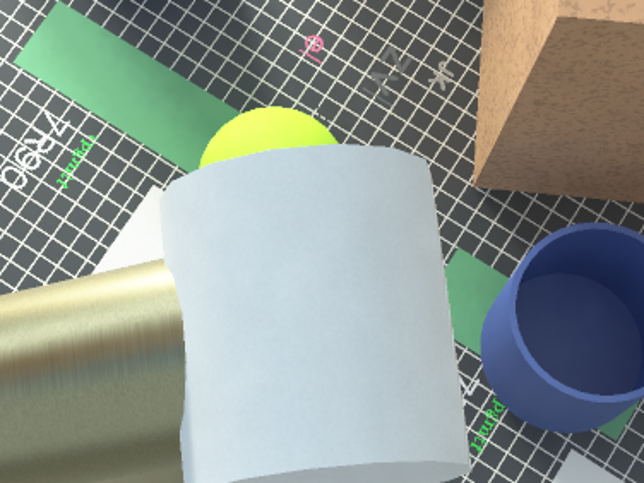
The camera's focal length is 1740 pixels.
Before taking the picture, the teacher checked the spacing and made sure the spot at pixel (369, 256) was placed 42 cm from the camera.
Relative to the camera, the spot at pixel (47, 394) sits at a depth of 44 cm.
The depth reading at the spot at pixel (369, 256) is 42 cm.
